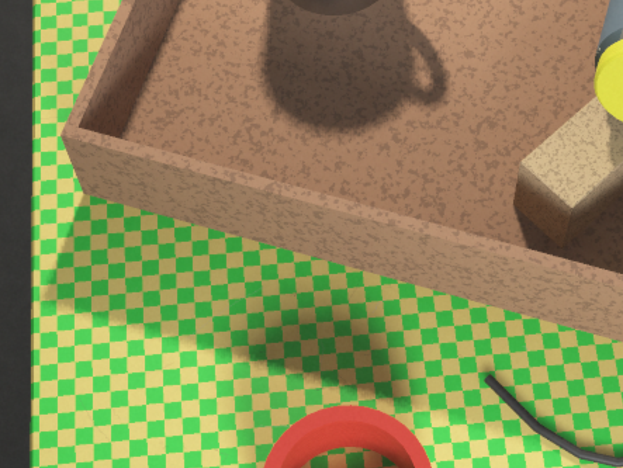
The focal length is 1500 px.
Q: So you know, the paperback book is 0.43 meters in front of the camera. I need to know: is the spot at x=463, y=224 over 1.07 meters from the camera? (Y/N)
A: N.
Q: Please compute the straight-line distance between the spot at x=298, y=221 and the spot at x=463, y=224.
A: The 3D distance between the spot at x=298, y=221 and the spot at x=463, y=224 comes to 0.109 meters.
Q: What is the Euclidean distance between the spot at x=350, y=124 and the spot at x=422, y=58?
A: In the real scene, the spot at x=350, y=124 and the spot at x=422, y=58 are separated by 0.068 meters, point to point.
